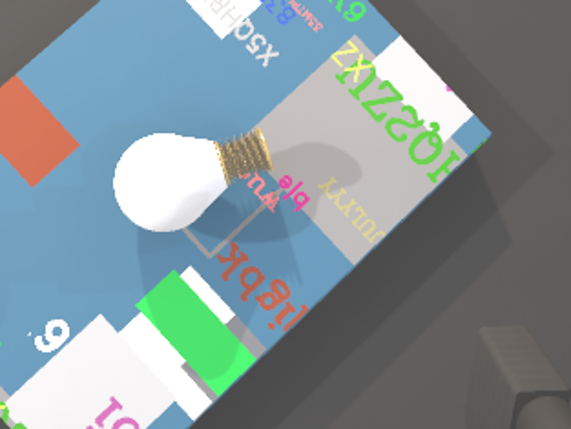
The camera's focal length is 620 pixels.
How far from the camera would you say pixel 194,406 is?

238 mm

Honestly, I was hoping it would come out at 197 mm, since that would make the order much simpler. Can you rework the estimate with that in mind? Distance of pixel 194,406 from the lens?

238 mm

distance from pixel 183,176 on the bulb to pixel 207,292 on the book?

54 mm

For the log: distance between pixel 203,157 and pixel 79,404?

103 mm

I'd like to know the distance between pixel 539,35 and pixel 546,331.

126 mm

